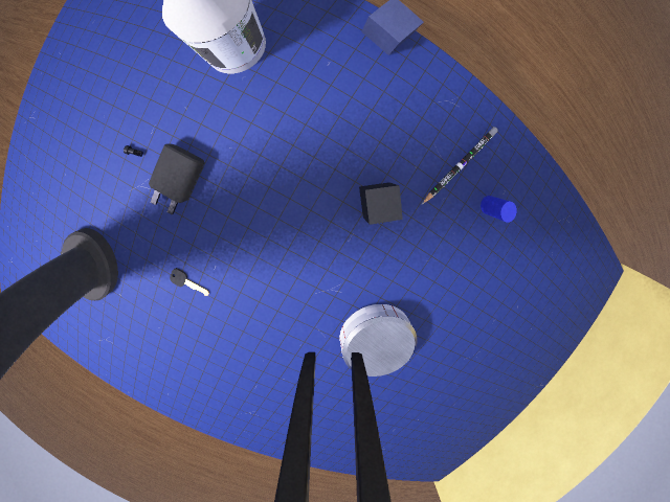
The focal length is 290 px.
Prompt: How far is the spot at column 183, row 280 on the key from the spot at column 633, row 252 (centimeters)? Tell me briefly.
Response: Roughly 271.9 centimetres.

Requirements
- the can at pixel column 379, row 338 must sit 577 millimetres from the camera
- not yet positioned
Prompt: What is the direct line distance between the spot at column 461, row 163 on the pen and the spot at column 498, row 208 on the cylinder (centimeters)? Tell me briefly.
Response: Estimated: 6 centimetres.

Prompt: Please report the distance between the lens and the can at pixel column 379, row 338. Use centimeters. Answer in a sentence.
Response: The can at pixel column 379, row 338 sits about 29.1 centimetres away.

